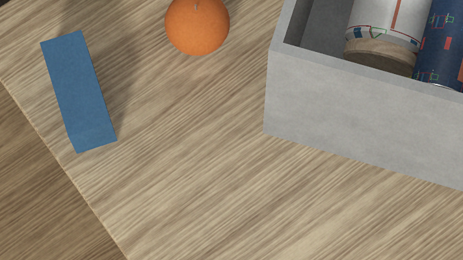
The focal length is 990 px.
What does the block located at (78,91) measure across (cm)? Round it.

5 centimetres

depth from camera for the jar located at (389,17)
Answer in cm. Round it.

92 centimetres

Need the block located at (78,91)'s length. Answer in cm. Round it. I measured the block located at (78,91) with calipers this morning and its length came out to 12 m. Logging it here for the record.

About 12 centimetres, going by the photo. Is 12 m a typo?

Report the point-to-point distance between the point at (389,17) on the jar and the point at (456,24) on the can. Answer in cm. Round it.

6 centimetres

